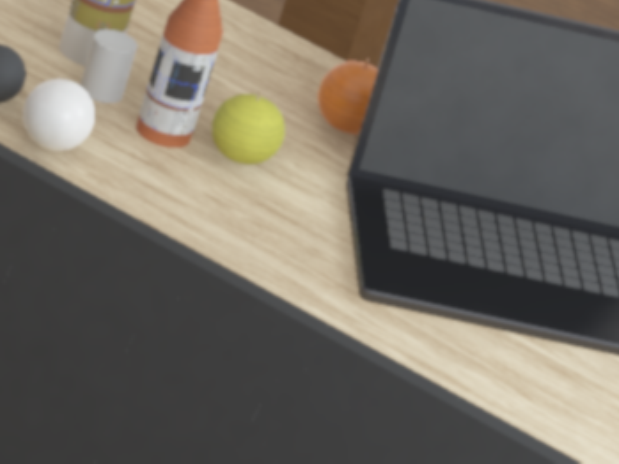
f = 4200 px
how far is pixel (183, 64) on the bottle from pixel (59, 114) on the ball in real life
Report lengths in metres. 0.14
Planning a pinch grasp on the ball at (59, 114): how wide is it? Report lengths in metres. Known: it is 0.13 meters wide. 0.13
